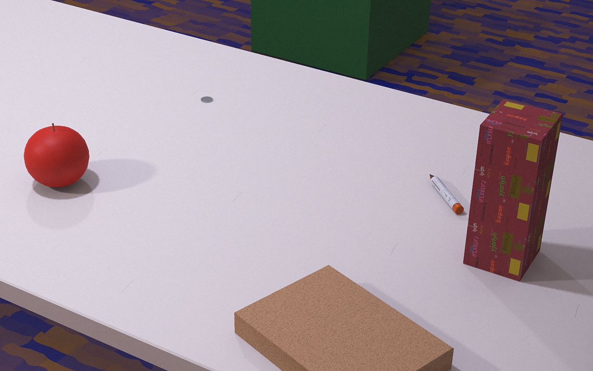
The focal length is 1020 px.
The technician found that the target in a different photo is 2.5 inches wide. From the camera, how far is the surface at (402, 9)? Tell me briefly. Its depth is about 129.1 inches.
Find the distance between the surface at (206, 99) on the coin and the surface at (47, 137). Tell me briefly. ~12.9 inches
